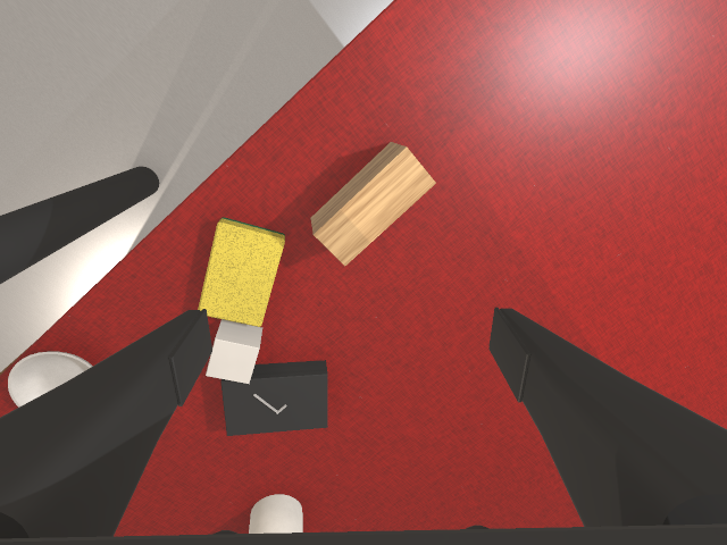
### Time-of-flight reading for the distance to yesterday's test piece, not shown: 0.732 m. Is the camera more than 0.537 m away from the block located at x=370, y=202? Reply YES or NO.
NO

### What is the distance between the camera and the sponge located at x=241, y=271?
It's roughly 0.466 m from the lens.

